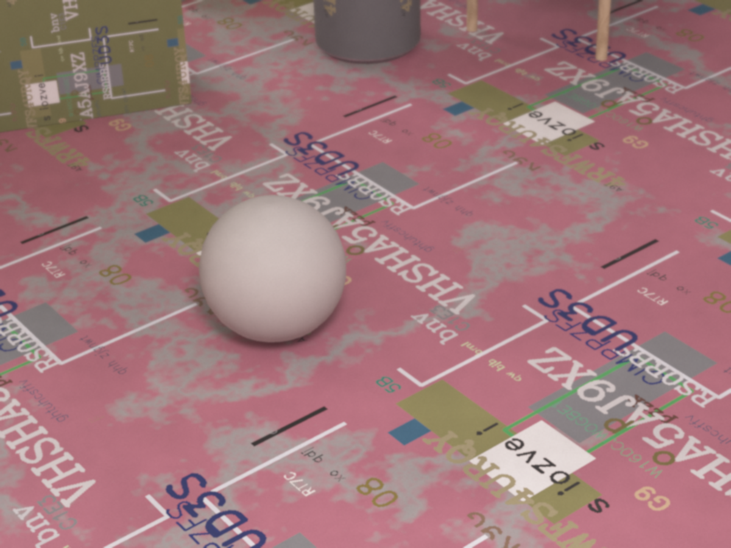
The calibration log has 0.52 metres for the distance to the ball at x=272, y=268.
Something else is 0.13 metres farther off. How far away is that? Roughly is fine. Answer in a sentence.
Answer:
It works out to 0.65 metres.
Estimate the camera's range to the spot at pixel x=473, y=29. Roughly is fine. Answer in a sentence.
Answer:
That's 0.76 metres.
